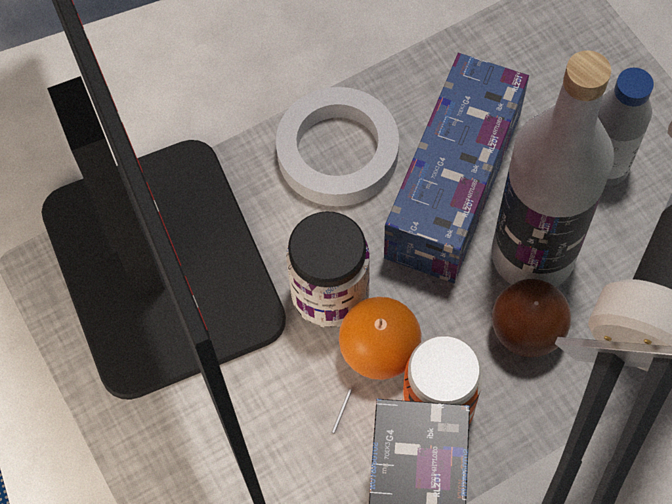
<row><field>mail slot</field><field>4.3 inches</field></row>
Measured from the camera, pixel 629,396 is 40.9 inches away.
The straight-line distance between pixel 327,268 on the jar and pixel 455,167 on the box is 6.2 inches.
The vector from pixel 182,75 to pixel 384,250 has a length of 10.9 inches.
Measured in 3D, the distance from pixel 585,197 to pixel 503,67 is 8.6 inches.
